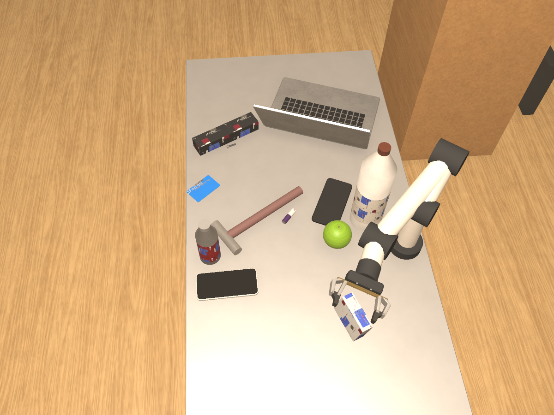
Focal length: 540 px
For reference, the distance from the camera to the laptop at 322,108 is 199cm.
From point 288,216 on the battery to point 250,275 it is 24cm.
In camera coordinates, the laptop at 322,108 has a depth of 199cm.
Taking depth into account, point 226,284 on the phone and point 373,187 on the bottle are 51cm apart.
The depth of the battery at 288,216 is 173cm.
